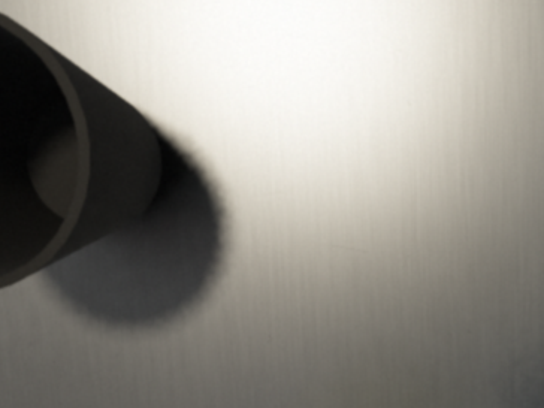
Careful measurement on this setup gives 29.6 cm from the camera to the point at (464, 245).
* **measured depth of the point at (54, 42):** 33.8 cm
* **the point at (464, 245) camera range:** 29.6 cm
